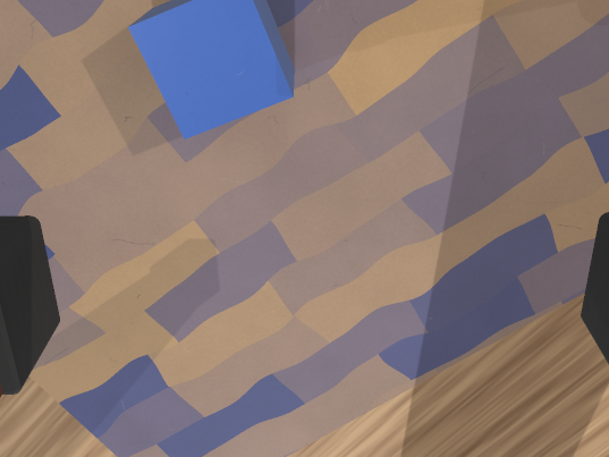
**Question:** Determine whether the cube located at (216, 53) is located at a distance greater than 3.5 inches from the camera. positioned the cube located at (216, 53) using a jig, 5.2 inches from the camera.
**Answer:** yes

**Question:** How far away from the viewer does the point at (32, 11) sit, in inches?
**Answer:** 6 inches

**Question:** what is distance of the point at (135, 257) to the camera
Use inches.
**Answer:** 7 inches

